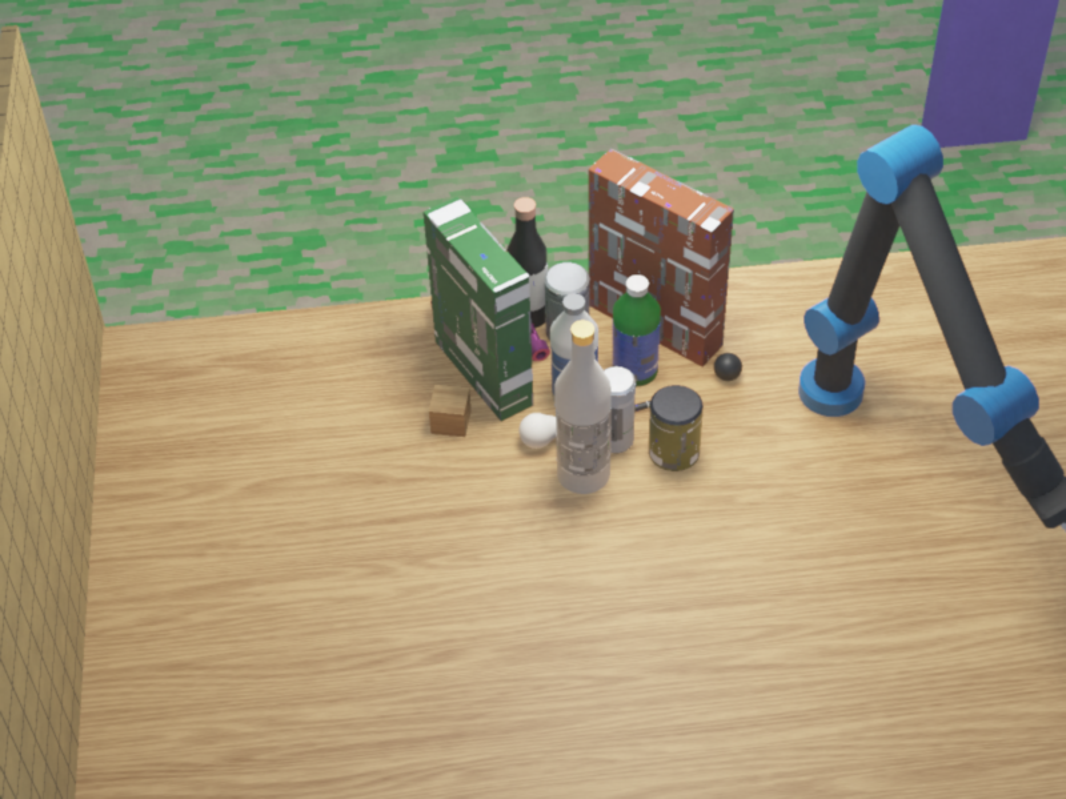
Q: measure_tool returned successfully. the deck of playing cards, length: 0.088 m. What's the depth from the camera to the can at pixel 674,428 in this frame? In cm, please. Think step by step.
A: Actual size: about 12.4 cm
Edges: (674, 470), (677, 385)
Apparent size = sqrt((677 - 674)^2 + (470 - 385)^2) = 85 px
Focal length: about 1860 px
Distance = focal length * actual size / apparent size = 1860 * 12.4 / 85 = 271.3 cm
